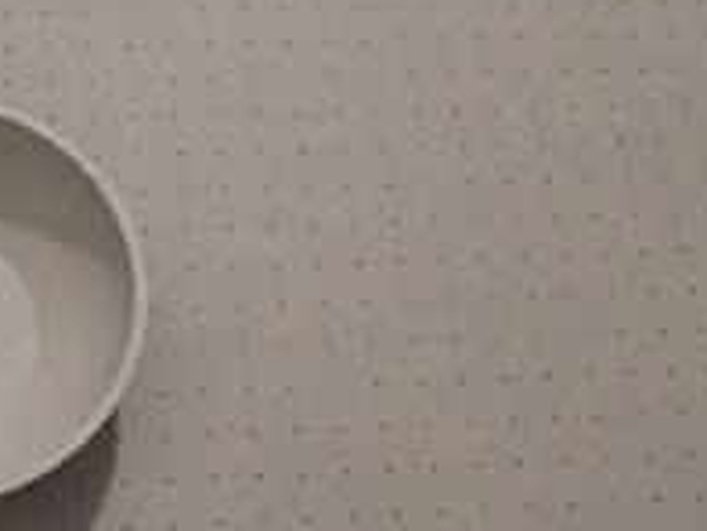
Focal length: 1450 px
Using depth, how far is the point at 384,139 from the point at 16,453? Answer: 0.144m.
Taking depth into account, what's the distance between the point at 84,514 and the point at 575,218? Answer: 0.164m.
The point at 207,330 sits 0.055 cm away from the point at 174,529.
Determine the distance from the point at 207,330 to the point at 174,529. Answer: That 0.055 cm doesn't fit this picture. I'd estimate 0.055m.
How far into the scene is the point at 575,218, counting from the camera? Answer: 0.429m.
